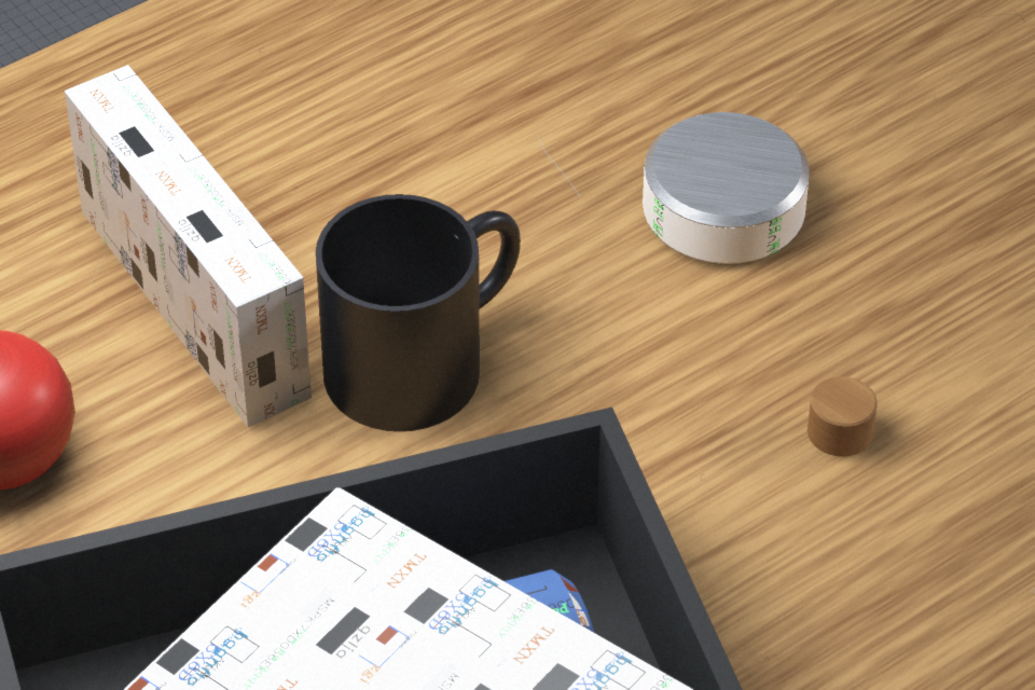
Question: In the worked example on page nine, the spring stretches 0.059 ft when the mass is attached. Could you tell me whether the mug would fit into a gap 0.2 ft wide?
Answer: nope

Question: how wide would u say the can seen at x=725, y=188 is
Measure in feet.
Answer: approx. 0.3 ft

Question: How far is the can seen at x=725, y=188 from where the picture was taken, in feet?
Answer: approx. 5 ft

